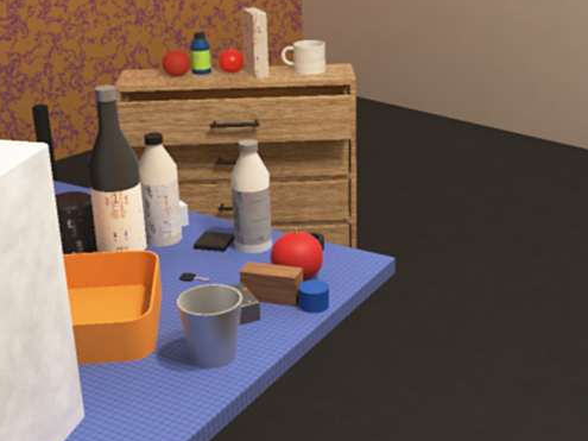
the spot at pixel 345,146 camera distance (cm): 263.5
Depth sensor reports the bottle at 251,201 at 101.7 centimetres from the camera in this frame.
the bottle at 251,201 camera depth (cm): 101.7
